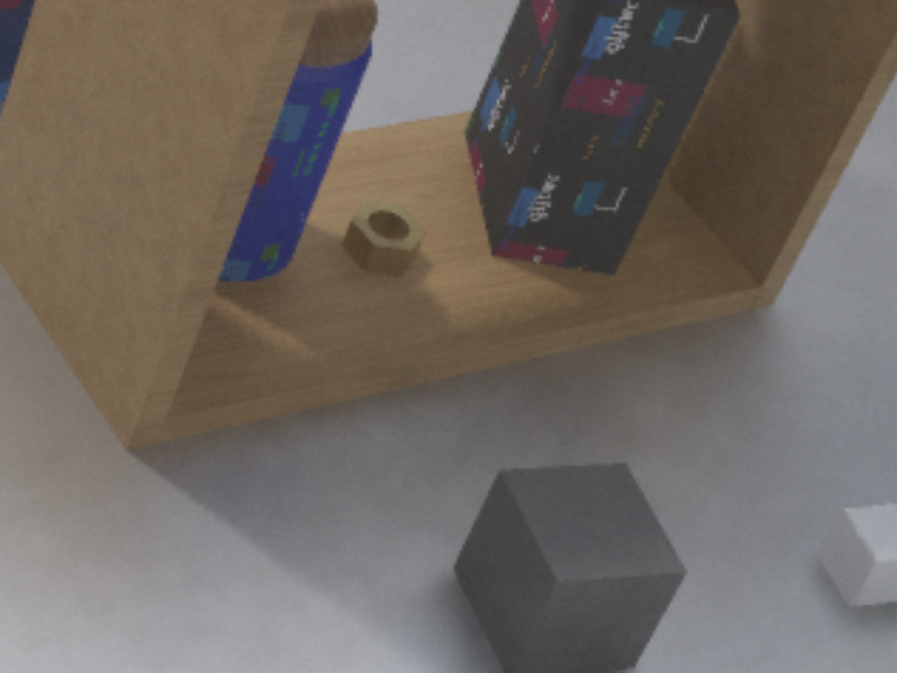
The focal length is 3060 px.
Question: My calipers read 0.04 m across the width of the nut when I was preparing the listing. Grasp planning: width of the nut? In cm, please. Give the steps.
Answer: Physical size = 4.0 cm (your figure)
There's nothing to calculate: the width is 4.0 cm.
